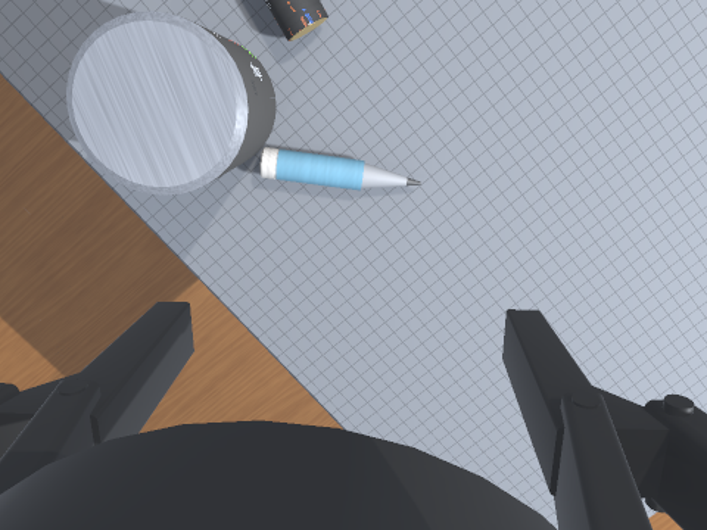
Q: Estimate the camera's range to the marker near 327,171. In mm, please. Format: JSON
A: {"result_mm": 357}
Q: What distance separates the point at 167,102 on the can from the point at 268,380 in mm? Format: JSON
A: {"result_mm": 962}
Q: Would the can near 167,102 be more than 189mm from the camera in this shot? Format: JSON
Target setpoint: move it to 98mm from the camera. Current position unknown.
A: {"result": true}
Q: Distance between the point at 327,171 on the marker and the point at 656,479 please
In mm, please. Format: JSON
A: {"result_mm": 279}
